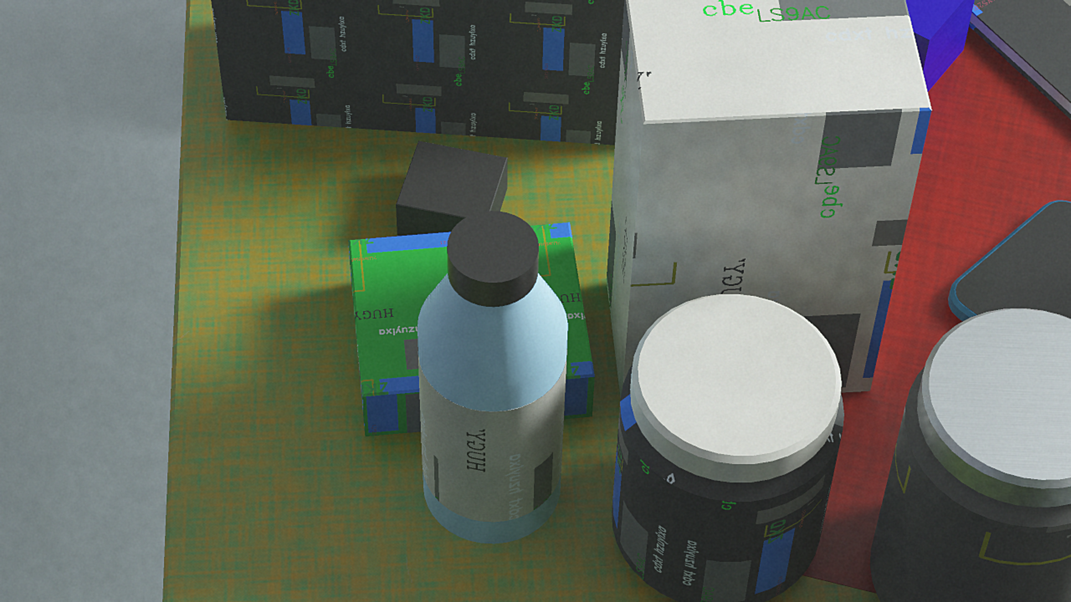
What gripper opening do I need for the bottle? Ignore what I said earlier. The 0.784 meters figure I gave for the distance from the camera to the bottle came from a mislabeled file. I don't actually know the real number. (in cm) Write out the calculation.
Distance ≈ 82.3 cm
Edge pixels: (419, 377), (565, 377)
Size in pixels = 565 - 419 = 146 px
Focal length ≈ 2410 px
Real size = distance × size in pixels / focal length = 82.3 × 146 / 2410 = 5.0 cm
